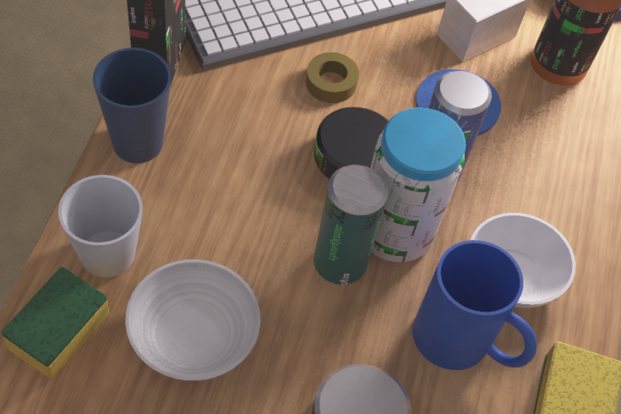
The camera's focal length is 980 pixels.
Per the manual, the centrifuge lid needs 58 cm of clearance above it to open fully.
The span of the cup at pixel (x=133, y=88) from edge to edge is 6.7 cm.
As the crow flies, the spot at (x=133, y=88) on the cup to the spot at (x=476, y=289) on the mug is 39.7 cm.
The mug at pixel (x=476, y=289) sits 91 cm from the camera.
